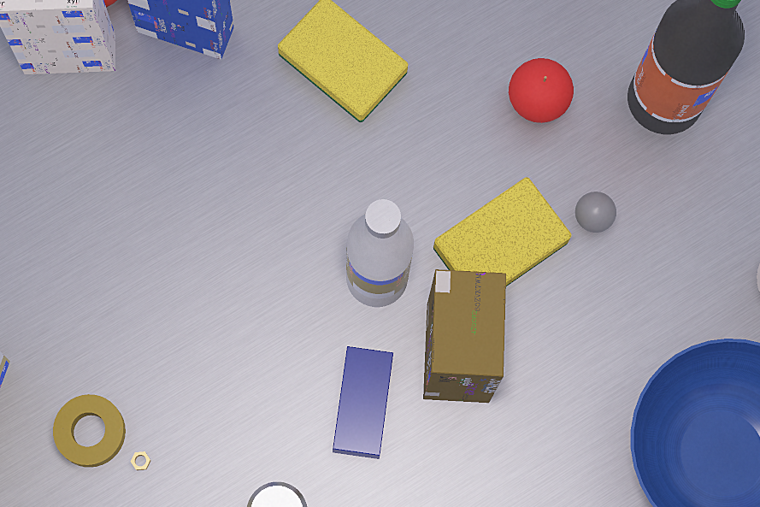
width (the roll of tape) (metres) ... 0.07
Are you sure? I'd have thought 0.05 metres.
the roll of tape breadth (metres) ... 0.07
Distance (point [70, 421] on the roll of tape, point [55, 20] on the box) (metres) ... 0.37
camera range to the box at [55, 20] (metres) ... 1.63
